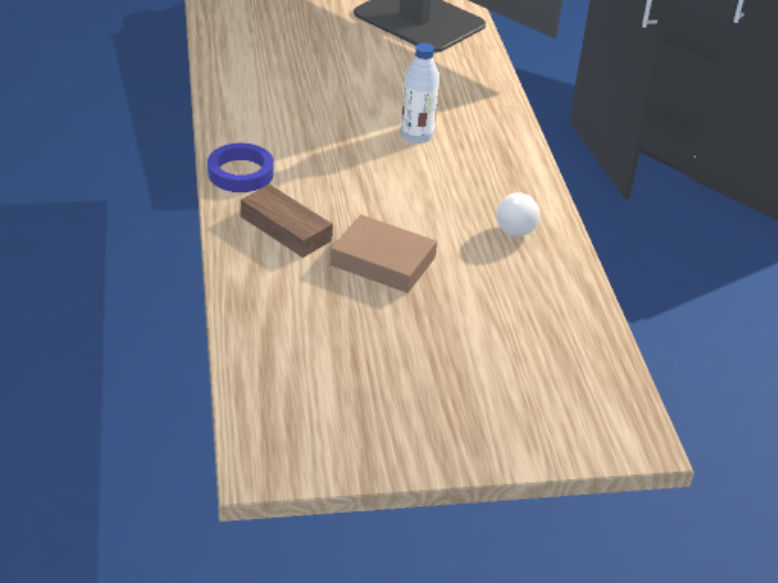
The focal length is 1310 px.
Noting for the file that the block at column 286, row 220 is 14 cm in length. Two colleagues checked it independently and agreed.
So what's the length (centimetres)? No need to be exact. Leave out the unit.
14

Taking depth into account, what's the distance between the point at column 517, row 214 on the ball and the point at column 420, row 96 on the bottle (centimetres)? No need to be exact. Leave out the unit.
29

